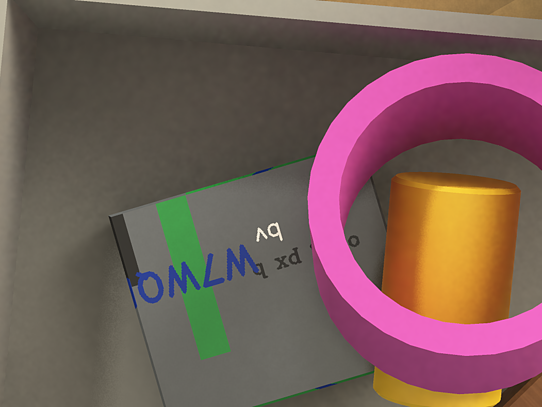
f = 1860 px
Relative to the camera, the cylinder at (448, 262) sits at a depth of 581 millimetres.
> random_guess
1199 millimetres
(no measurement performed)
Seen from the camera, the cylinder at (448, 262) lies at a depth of 581 millimetres.
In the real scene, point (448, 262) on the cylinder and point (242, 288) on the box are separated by 81 millimetres, point to point.
